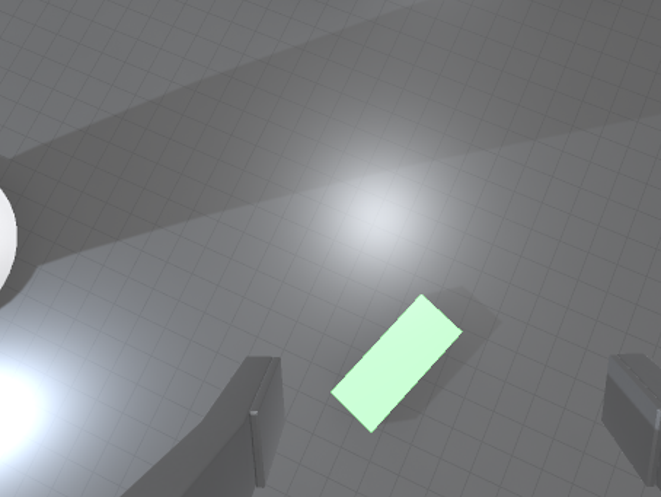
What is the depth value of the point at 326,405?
0.24m
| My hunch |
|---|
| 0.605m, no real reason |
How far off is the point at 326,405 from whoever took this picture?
0.24m
